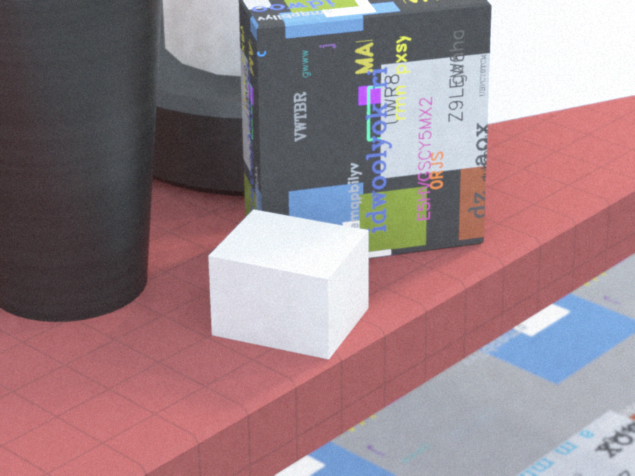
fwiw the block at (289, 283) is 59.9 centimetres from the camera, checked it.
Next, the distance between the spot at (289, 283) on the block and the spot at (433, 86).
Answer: About 9.2 centimetres
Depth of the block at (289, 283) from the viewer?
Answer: 59.9 centimetres
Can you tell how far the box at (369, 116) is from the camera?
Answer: About 64 centimetres
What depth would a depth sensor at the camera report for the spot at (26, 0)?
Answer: About 56.3 centimetres
